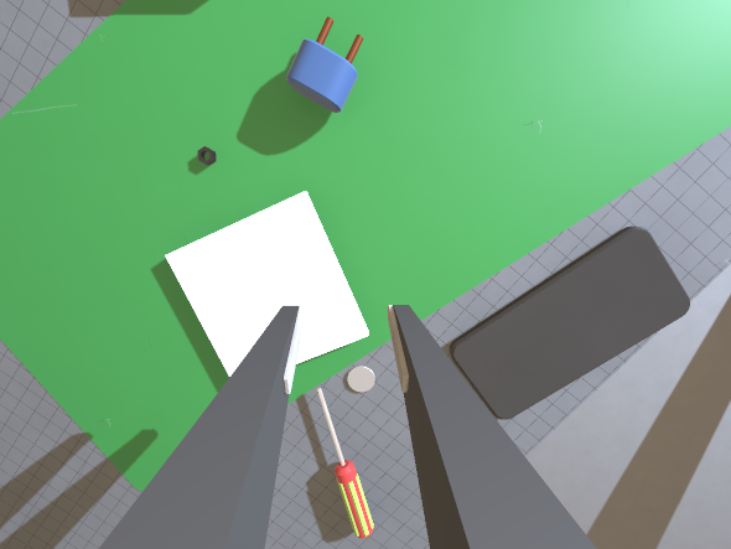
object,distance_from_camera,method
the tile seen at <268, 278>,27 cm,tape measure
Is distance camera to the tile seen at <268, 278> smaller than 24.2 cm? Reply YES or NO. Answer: NO.
